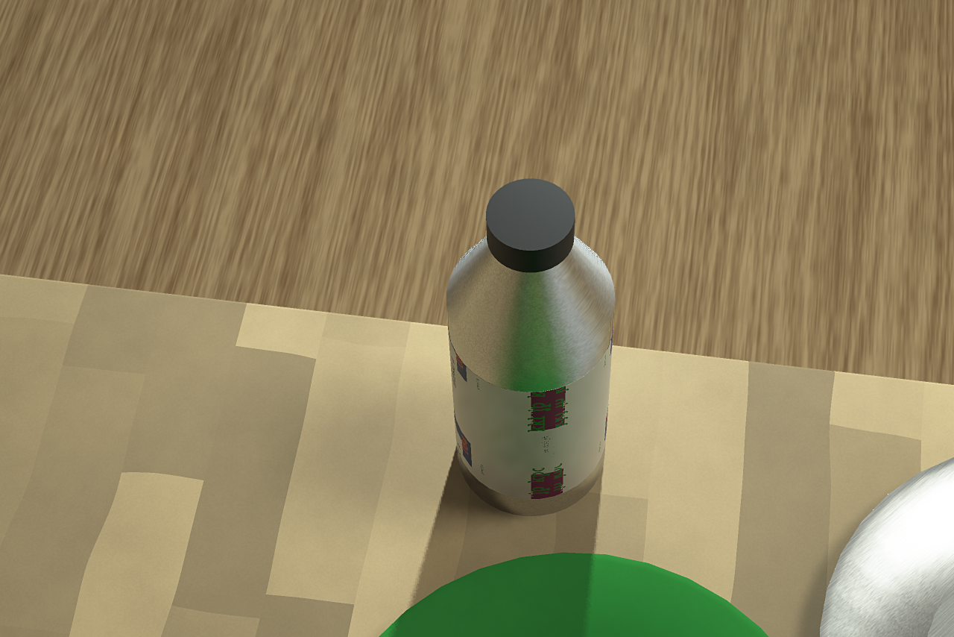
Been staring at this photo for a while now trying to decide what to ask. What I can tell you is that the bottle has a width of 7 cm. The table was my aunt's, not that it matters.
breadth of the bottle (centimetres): 7
